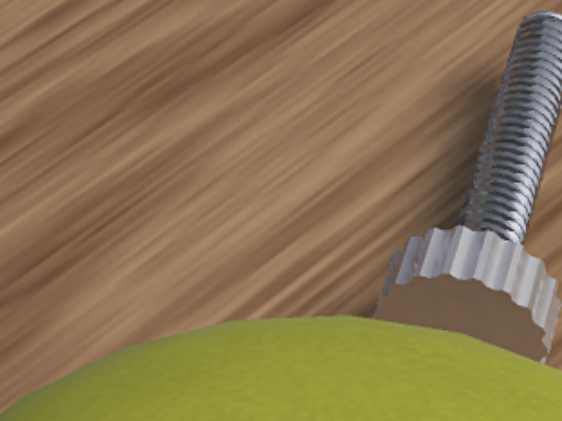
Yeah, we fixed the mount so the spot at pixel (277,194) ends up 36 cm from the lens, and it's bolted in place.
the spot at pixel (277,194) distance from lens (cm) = 36
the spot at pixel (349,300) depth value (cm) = 34.4
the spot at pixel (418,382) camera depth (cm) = 20.5
